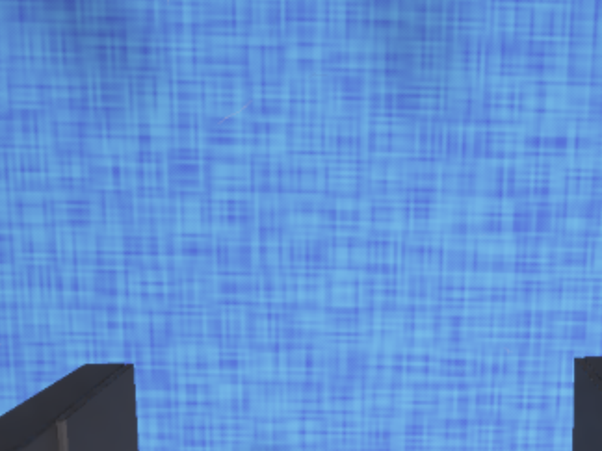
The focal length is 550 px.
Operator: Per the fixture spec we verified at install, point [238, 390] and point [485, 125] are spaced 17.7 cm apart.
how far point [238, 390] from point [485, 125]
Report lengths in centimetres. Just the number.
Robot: 17.7
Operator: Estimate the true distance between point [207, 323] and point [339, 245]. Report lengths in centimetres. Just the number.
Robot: 7.5
